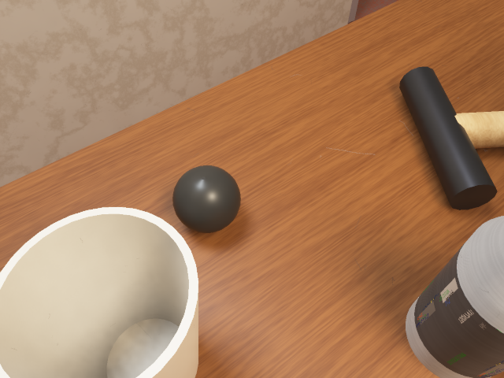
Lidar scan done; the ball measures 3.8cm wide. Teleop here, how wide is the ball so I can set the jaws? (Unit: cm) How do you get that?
Actual span = 3.8 cm (given)
Answer: 3.8 cm
